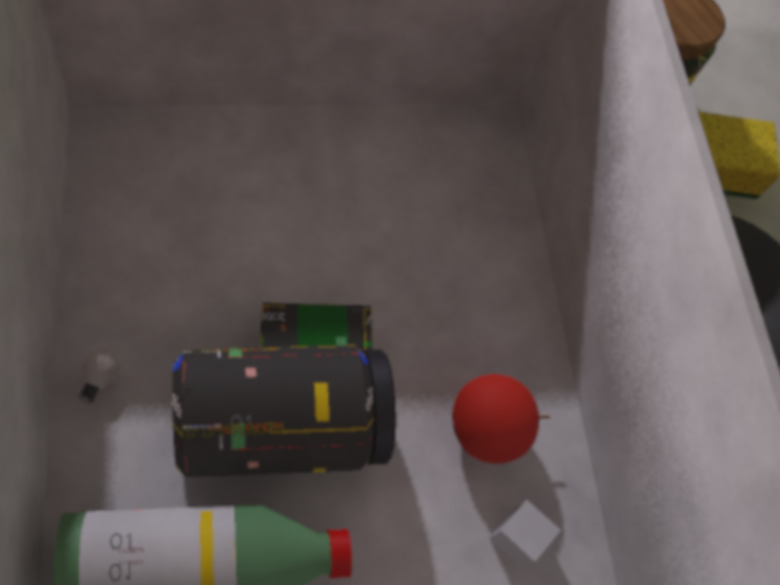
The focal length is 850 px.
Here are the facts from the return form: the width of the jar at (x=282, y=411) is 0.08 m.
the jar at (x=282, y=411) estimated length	0.14 m
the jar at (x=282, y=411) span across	0.08 m
